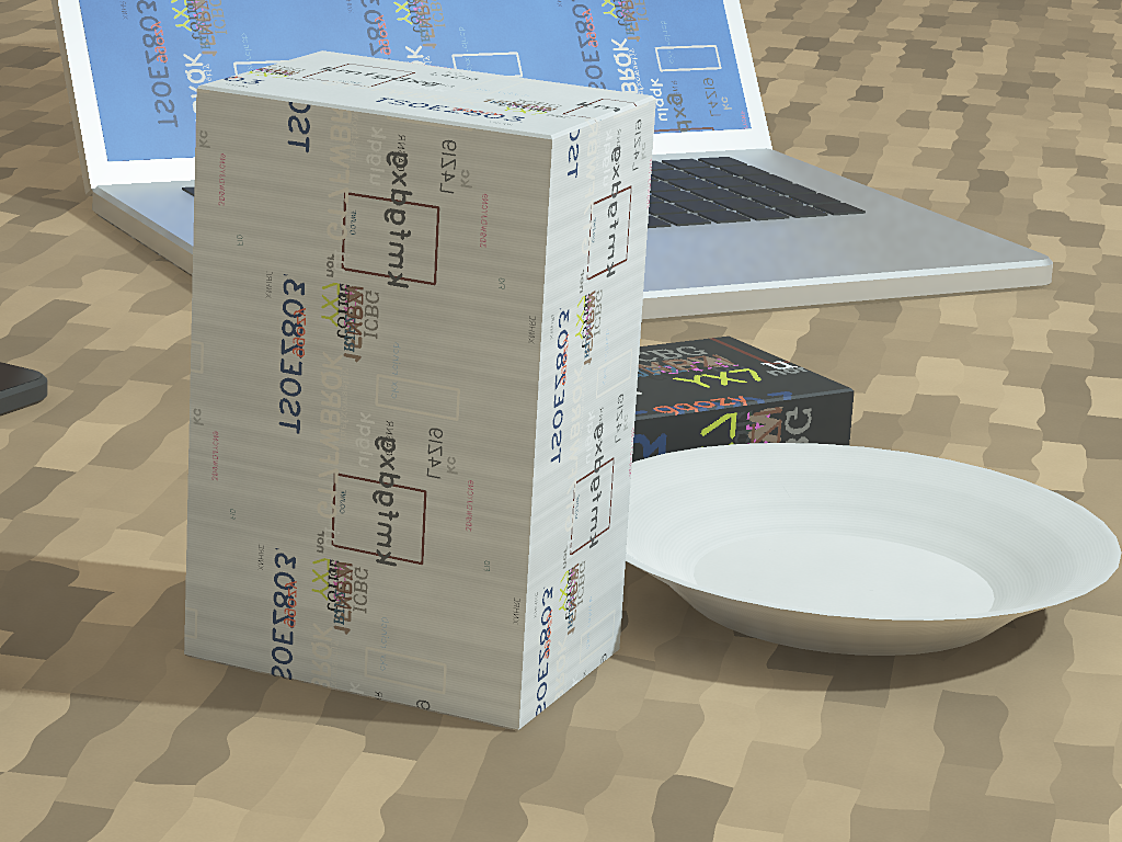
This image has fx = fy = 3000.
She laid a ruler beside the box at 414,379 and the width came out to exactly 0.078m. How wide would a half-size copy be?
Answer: 0.039m.
